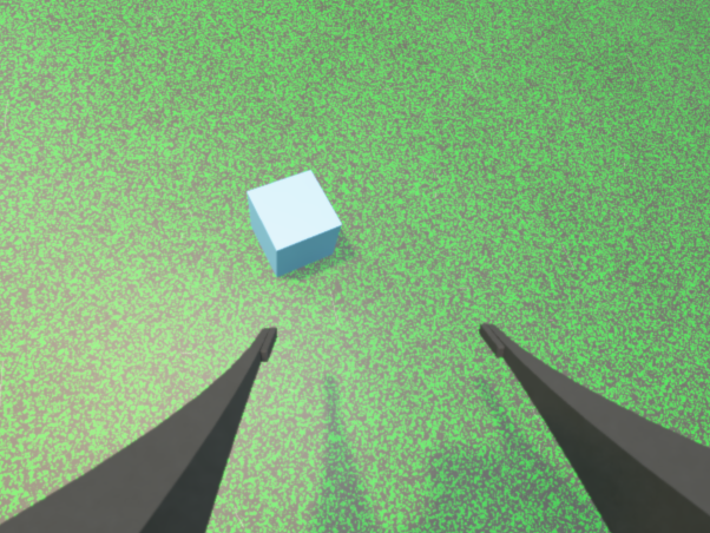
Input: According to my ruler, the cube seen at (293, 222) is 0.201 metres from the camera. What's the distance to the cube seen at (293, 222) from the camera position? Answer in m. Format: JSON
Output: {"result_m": 0.201}
